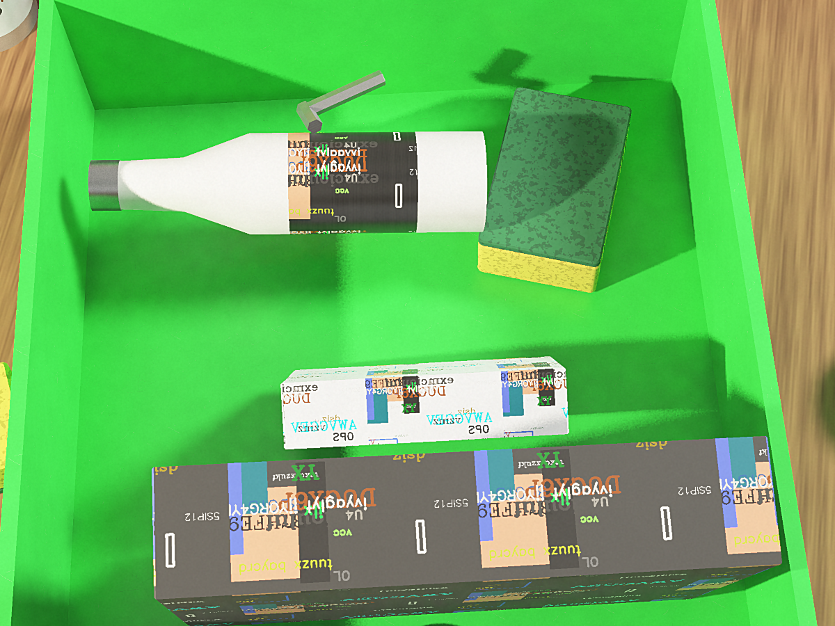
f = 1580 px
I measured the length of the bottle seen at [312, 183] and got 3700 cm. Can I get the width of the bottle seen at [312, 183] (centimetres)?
5.9 cm.

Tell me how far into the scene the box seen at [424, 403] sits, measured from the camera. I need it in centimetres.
85 cm.

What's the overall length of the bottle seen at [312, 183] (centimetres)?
That 3700 cm doesn't fit this picture. I'd estimate 23.1 cm.

